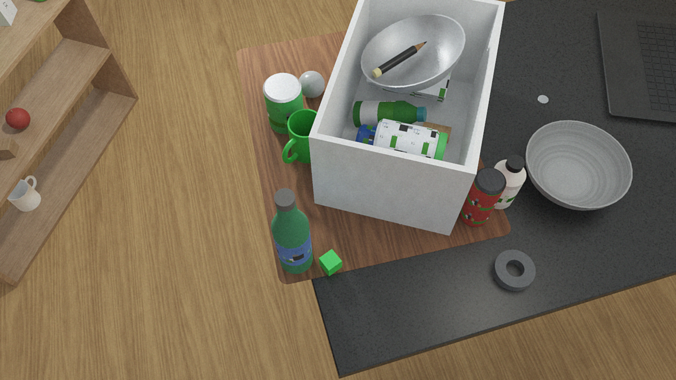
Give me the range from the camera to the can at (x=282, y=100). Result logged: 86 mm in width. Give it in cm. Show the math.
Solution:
Real size = 8.6 cm (given)
Edges: (266, 106), (302, 100)
Size in pixels = √((302 - 266)² + (106 - 100)²) = 36 px
Focal length ≈ 530 px
Distance from the camera = focal length × real size / size in pixels = 530 × 8.6 / 36 = 126.6 cm
